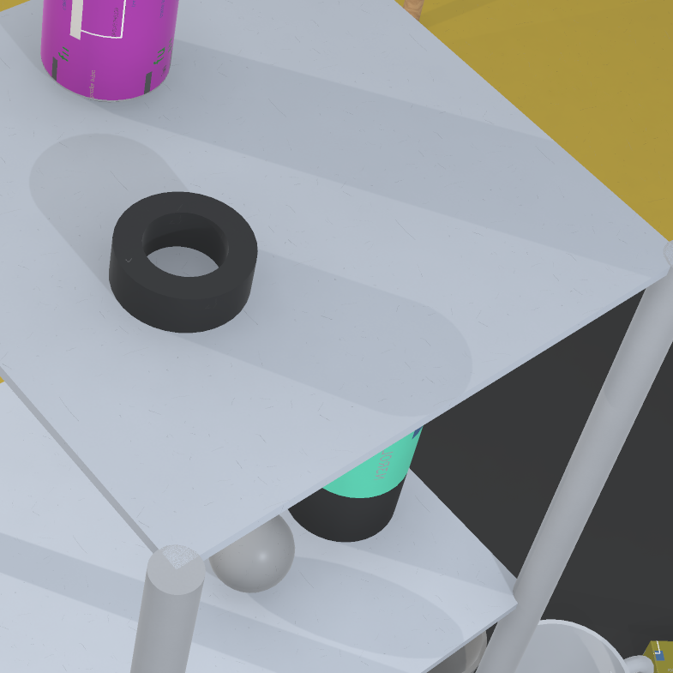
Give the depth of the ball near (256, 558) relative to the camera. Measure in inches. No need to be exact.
34 inches
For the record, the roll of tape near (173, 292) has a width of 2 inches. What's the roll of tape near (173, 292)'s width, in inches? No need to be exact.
2 inches
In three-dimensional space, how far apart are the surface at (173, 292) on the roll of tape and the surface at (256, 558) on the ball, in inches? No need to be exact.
10 inches
